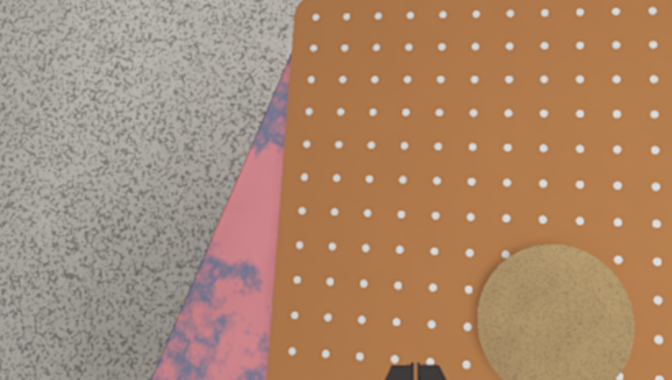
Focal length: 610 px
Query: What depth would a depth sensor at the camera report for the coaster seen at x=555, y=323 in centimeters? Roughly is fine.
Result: 36 centimetres
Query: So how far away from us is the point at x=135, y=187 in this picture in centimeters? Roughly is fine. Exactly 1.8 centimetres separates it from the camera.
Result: It looks closer to 135 centimetres, so I'd double-check that 1.8 centimetres.
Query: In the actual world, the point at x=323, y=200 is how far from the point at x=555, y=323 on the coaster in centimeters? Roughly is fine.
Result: 17 centimetres
